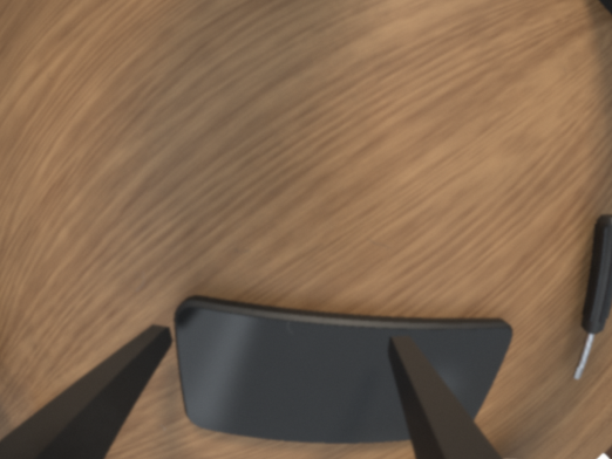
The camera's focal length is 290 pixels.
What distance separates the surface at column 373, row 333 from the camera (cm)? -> 9.9
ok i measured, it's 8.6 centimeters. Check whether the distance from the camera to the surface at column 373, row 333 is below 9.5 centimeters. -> yes
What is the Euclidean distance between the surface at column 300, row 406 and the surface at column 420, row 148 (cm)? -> 9.7
